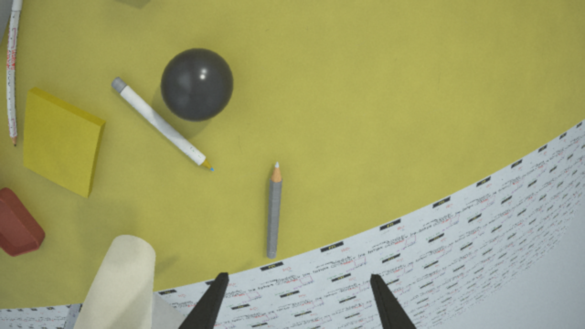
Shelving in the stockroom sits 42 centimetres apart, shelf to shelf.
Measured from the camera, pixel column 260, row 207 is 22.7 centimetres away.
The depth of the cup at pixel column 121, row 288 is 16.7 centimetres.
